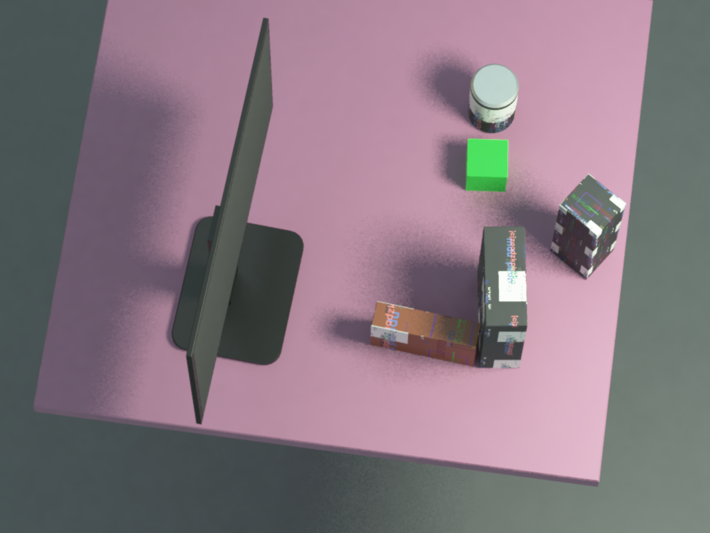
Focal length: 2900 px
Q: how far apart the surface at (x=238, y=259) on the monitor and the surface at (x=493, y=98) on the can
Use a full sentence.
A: The vector from the surface at (x=238, y=259) on the monitor to the surface at (x=493, y=98) on the can has a length of 0.47 meters.
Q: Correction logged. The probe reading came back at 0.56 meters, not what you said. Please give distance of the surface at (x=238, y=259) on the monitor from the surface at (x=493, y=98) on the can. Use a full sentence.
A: The 3D distance between the surface at (x=238, y=259) on the monitor and the surface at (x=493, y=98) on the can comes to 0.56 meters.
